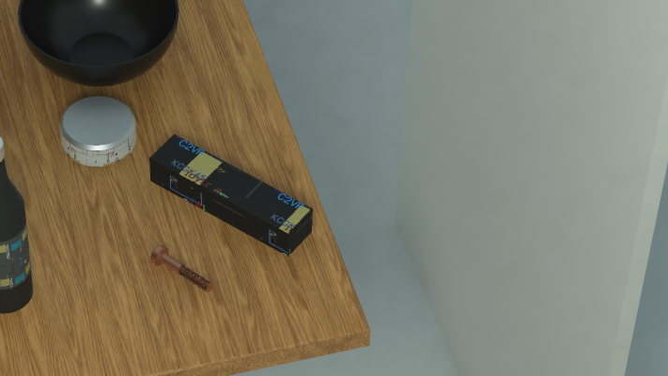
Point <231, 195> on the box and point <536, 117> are 0.41 metres apart.
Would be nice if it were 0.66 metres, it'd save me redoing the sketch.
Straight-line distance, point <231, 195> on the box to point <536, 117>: 0.41 metres.
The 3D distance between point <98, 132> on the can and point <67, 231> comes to 0.13 metres.
